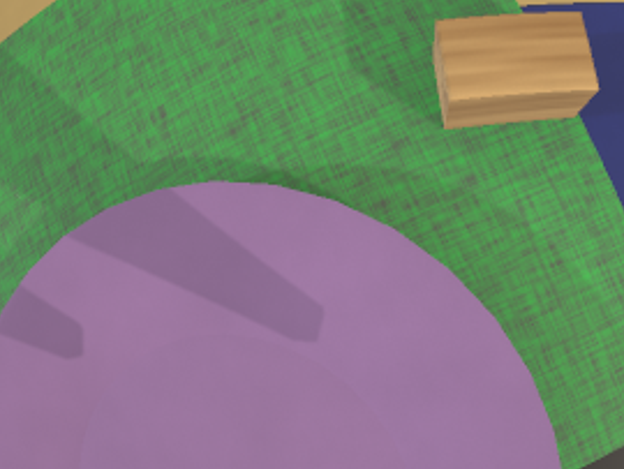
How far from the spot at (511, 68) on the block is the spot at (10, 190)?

20.3 cm.

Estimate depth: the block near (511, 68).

15.5 cm.

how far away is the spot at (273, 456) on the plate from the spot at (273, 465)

0.3 cm.

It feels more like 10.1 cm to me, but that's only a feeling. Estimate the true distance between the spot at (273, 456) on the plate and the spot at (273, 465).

0.3 cm.

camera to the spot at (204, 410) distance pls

18.9 cm.

